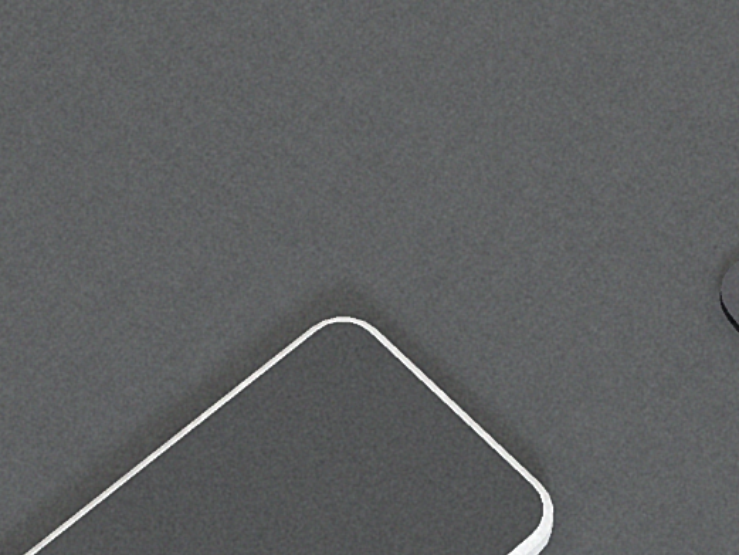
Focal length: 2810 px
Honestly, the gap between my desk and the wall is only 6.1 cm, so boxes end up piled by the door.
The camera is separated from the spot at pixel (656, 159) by 64.8 cm.
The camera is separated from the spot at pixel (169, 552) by 58.9 cm.
